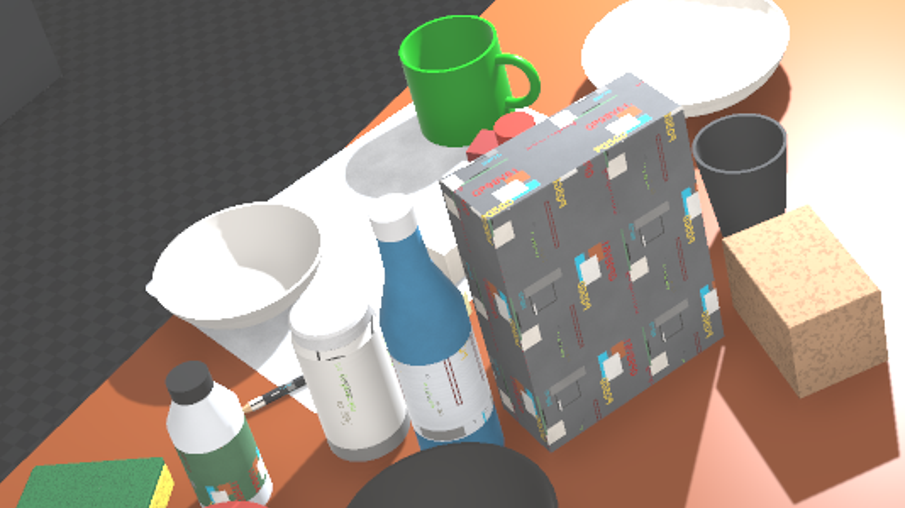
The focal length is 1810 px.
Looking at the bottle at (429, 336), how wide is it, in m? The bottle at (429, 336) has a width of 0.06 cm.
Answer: About 0.06 metres, going by the photo. Is 0.06 cm a typo?
